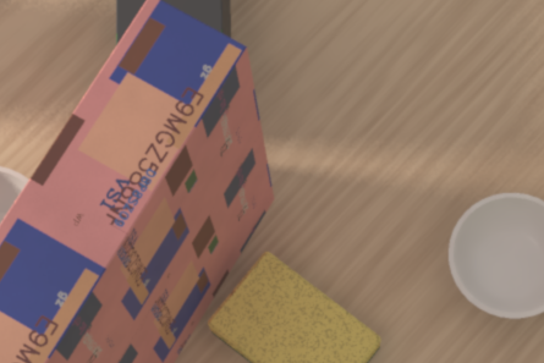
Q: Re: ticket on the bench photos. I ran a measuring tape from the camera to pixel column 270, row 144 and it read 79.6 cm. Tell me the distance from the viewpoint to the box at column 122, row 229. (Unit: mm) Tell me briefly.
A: The range from the camera to the box at column 122, row 229 is 571mm.
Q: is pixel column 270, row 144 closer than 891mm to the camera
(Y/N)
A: Y
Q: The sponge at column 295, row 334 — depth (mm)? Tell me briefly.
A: Measured from the camera, the sponge at column 295, row 334 is 748mm away.
